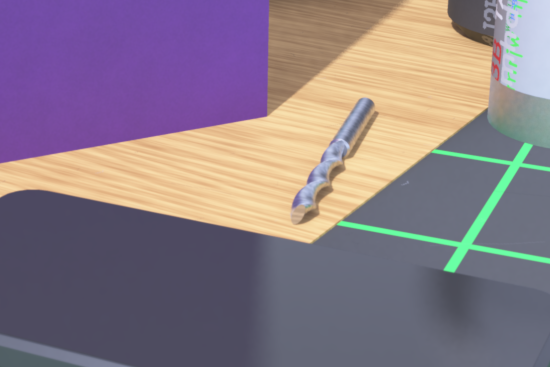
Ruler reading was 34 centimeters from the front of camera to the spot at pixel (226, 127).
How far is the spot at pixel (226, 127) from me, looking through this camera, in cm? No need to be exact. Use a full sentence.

The z-distance from the camera to the spot at pixel (226, 127) is 34 centimeters.

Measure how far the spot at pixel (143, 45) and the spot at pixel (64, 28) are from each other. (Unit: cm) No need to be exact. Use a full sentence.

As the crow flies, the spot at pixel (143, 45) to the spot at pixel (64, 28) is 2 centimeters.

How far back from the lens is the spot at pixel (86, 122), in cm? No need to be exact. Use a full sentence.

The spot at pixel (86, 122) is at a depth of 32 centimeters.

